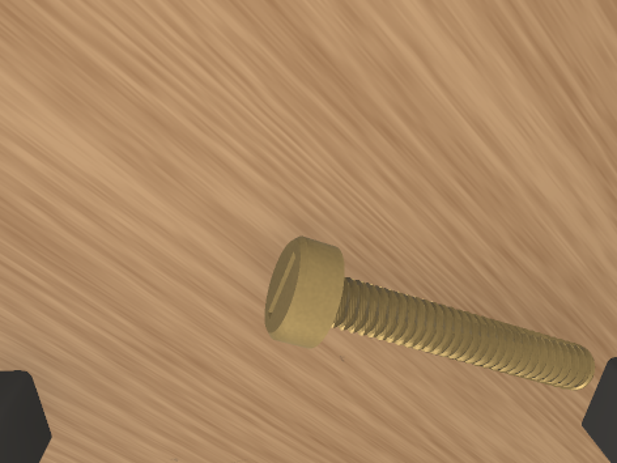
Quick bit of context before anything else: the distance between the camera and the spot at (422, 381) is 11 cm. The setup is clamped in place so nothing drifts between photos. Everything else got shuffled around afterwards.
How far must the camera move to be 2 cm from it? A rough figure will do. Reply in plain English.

That comes to 9 cm.

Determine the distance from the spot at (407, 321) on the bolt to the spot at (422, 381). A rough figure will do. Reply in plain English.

The spot at (407, 321) on the bolt and the spot at (422, 381) are 3 cm apart.

